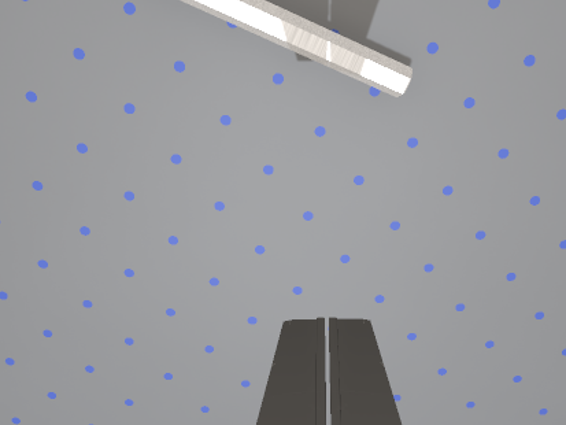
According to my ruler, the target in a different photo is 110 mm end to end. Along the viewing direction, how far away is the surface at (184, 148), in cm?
Roughly 20.3 cm.
